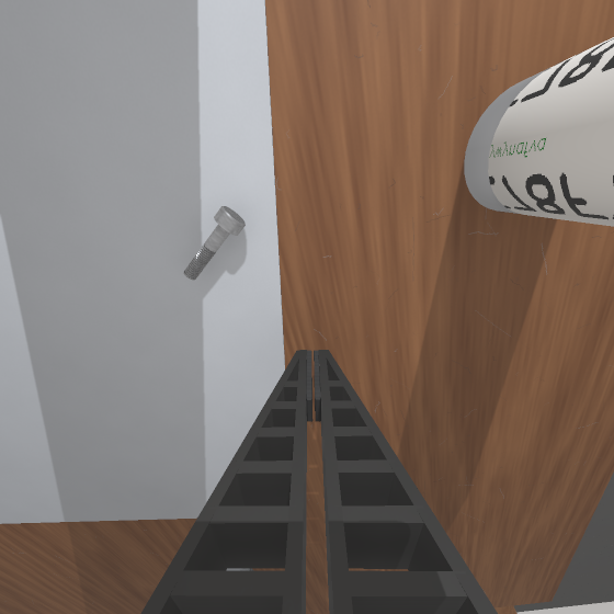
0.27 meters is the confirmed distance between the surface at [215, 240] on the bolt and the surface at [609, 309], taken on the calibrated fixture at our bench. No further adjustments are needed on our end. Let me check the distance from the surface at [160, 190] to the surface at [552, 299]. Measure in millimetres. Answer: 259
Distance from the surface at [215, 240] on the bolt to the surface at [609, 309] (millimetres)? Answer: 270
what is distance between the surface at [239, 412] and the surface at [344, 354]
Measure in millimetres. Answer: 102
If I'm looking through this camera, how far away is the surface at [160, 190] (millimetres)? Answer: 139
